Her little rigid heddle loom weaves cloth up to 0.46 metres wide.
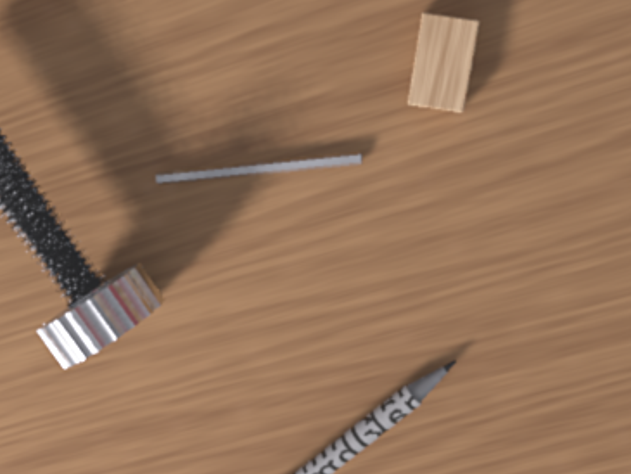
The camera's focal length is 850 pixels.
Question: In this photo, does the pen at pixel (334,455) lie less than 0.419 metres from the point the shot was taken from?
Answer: Yep.

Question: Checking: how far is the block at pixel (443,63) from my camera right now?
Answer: Approximately 0.317 metres.

